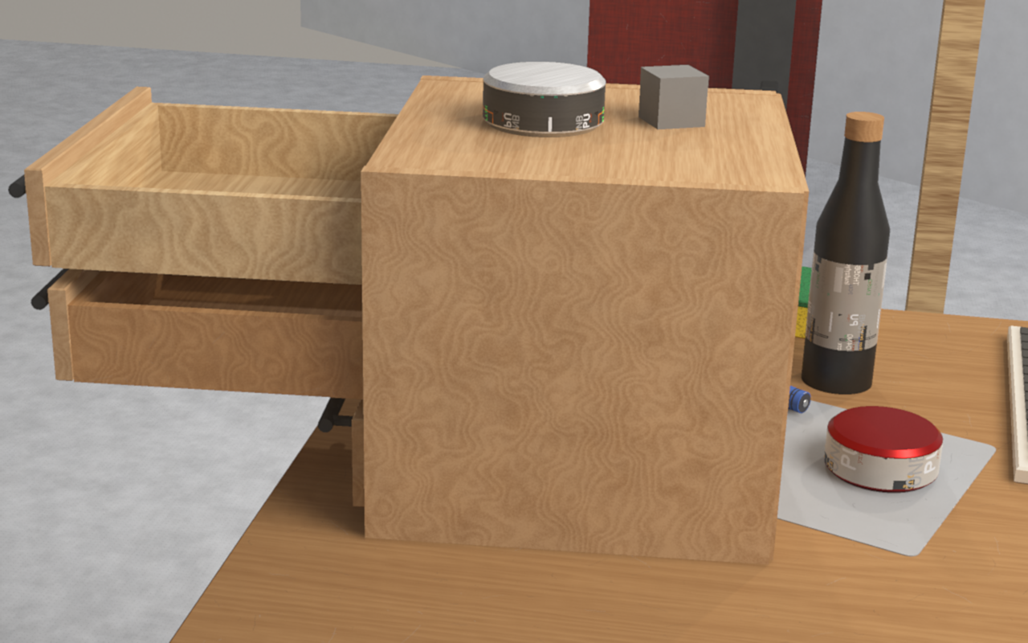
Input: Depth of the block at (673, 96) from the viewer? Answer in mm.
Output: 1097 mm
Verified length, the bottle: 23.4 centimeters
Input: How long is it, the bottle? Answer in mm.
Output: 234 mm
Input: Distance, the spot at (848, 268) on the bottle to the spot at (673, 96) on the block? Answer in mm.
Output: 272 mm
